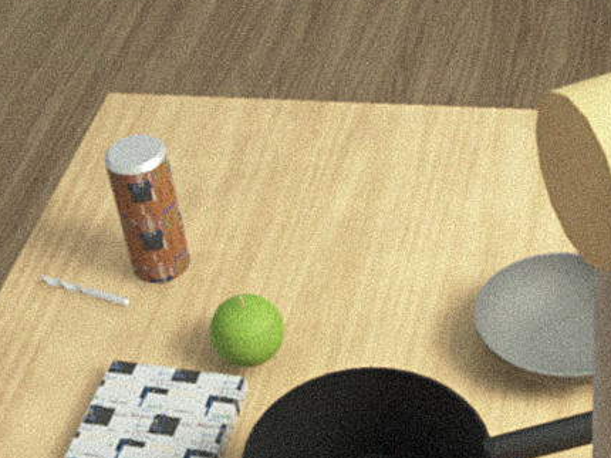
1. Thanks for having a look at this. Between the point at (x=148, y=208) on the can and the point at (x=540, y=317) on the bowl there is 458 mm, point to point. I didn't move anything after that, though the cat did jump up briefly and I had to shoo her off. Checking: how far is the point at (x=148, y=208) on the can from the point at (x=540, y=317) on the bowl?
458 mm.
